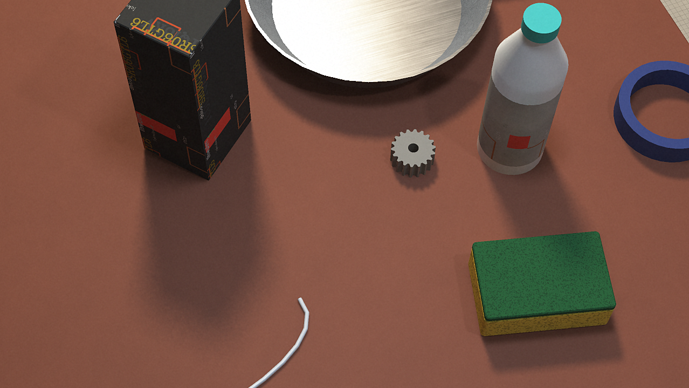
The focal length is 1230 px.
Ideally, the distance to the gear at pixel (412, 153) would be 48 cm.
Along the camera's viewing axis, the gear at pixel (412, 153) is 110.2 cm out.
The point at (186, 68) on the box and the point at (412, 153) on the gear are 24.3 cm apart.
